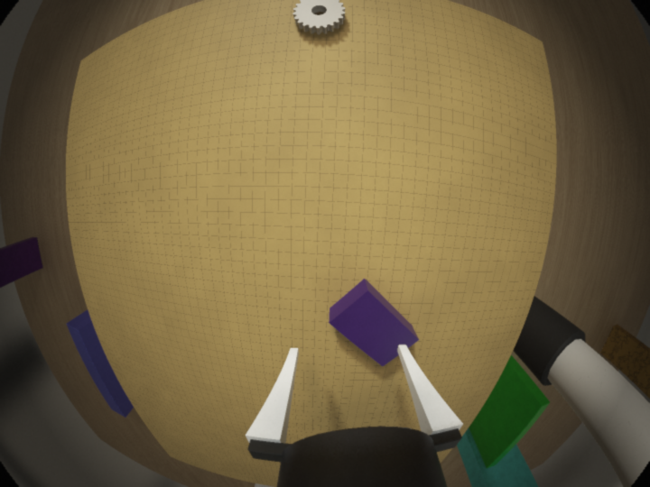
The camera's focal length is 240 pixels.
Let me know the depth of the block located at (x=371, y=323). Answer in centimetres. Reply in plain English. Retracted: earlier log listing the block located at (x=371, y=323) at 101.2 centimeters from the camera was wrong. About 16.4 cm.
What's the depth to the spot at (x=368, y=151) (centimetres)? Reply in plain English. The spot at (x=368, y=151) sits about 15.6 cm away.
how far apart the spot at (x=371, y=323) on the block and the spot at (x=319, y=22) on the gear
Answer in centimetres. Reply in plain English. Straight line: 22.2 cm.
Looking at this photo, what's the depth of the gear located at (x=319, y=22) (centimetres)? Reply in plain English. 12.3 cm from the camera.
